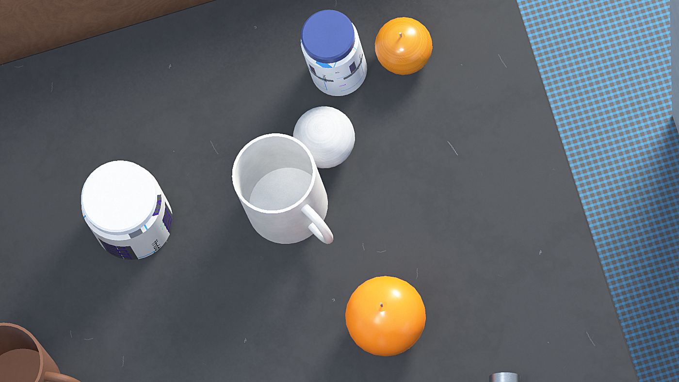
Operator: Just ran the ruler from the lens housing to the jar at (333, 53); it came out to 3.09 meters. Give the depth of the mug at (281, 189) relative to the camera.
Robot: 3.16 meters
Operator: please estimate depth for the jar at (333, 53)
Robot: 3.09 meters
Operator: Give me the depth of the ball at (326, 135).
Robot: 3.11 meters
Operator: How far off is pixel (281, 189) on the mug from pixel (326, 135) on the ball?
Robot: 0.09 meters
